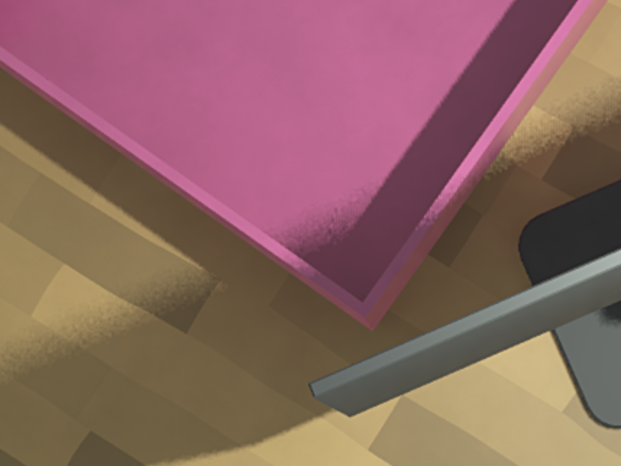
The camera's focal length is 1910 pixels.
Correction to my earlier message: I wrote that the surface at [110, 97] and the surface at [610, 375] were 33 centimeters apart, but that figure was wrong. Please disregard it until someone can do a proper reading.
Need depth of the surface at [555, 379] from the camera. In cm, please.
141 centimeters.
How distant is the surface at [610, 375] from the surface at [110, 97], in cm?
Straight line: 43 centimeters.
